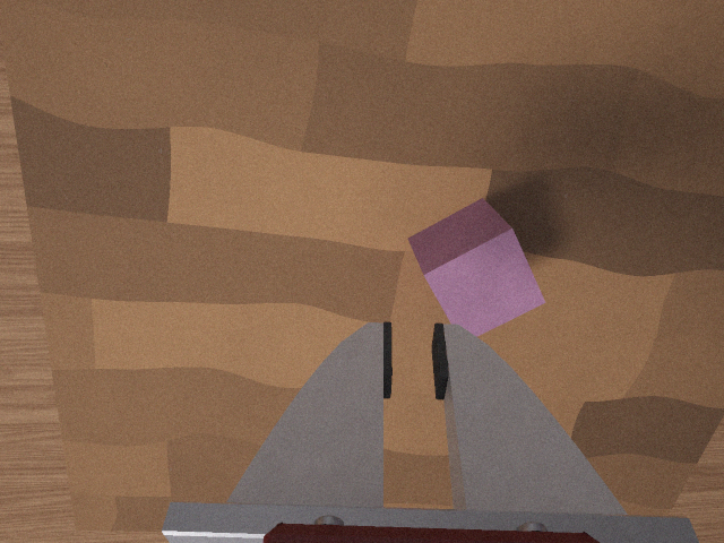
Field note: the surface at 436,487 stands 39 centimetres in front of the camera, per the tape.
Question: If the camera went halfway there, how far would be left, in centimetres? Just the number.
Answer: 19.5

